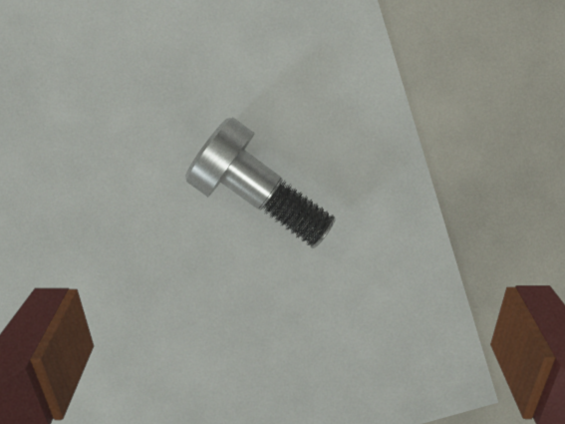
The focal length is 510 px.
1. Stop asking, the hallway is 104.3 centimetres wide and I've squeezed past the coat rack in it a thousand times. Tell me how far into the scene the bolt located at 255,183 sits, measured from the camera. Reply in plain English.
23.8 centimetres or so.
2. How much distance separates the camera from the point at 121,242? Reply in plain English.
27.8 centimetres from the camera.
